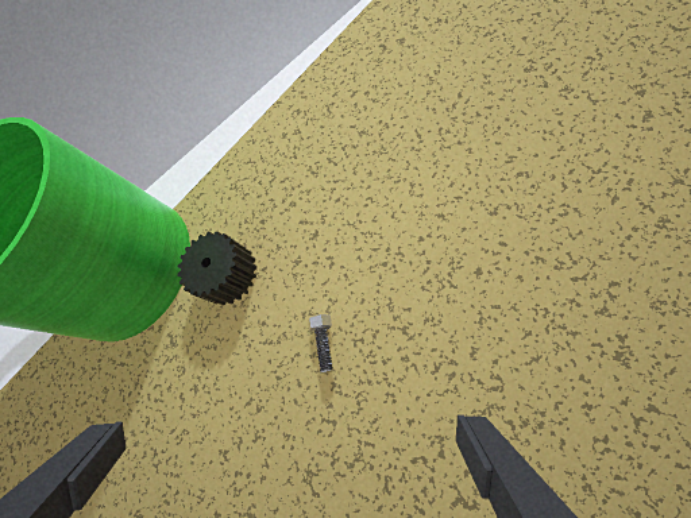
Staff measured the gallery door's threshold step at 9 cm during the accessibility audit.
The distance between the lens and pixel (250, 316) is 18.4 cm.
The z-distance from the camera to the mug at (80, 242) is 15 cm.
